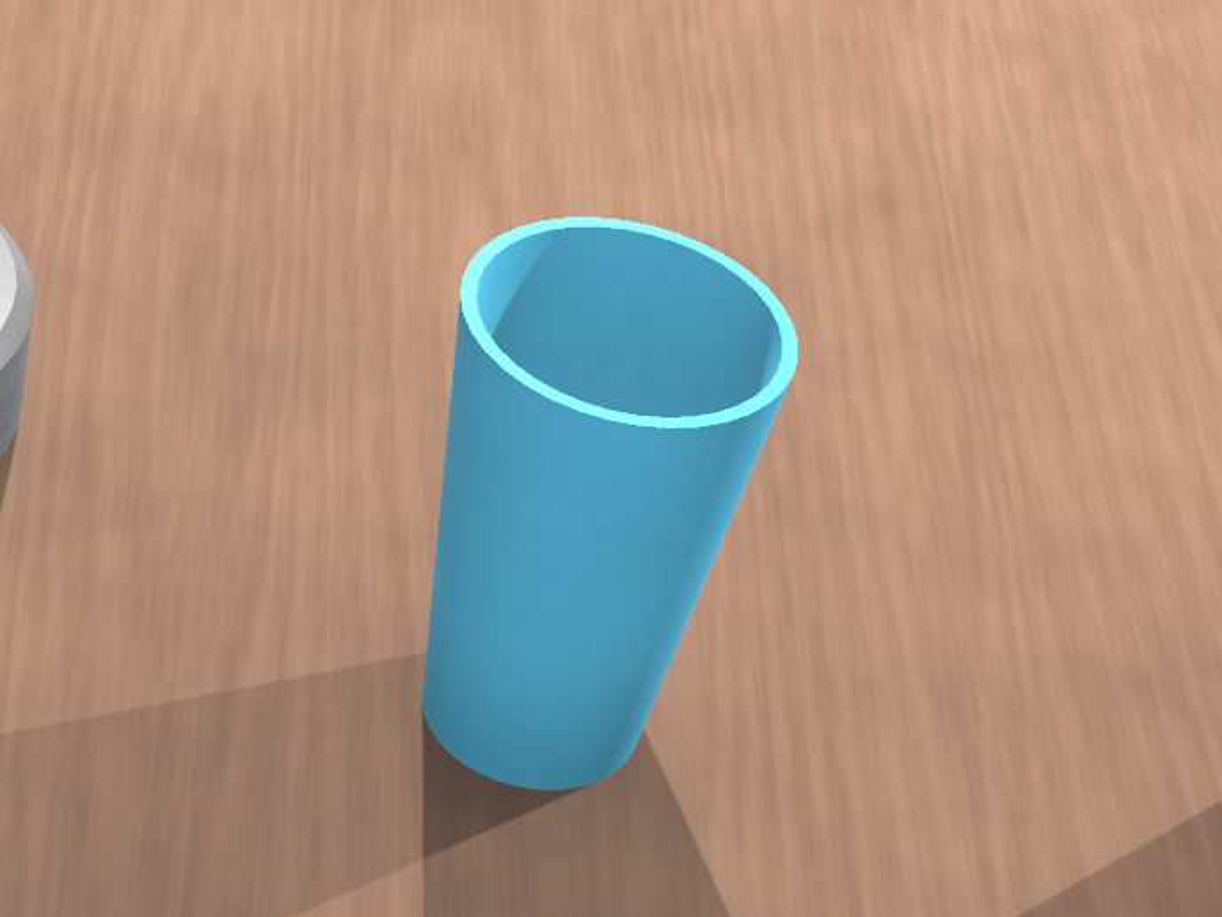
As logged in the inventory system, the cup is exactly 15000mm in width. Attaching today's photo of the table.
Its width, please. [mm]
It looks closer to 56mm, so I'd double-check that 15000mm.
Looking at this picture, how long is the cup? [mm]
113mm
